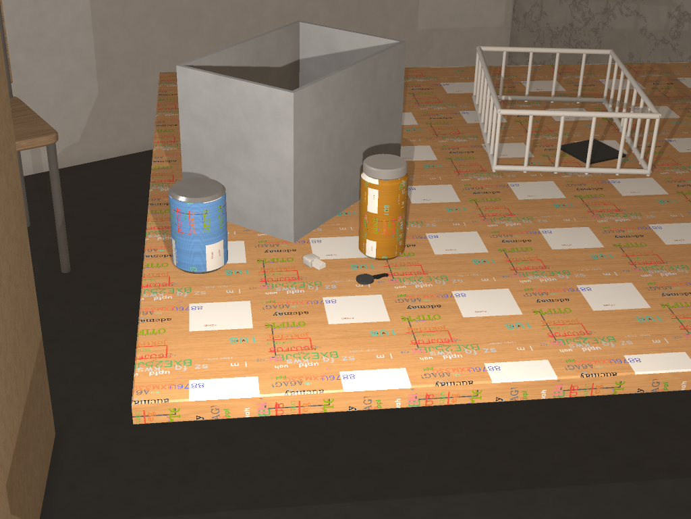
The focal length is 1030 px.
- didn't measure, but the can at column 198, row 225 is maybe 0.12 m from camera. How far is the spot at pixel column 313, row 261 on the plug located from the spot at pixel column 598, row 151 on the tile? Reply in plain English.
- ~0.64 m
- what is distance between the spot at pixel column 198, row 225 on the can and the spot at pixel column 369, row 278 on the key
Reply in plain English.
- Roughly 0.23 m in a straight line.
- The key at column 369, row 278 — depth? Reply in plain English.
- 1.35 m from the camera.
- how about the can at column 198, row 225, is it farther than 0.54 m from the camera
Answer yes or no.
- Yes
